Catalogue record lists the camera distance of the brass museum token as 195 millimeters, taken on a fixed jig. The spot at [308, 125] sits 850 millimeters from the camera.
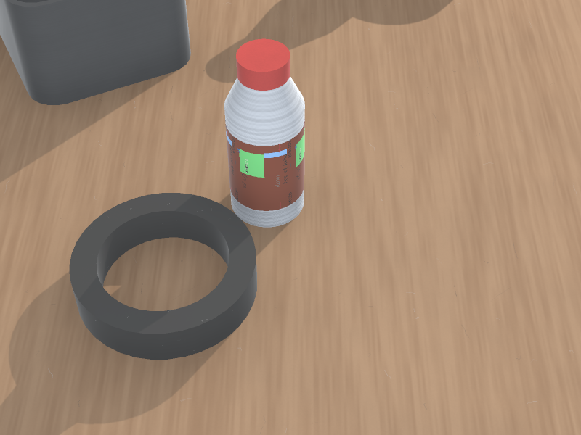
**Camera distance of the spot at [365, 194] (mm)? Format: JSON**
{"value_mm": 791}

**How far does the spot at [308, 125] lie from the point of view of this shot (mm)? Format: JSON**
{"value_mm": 850}

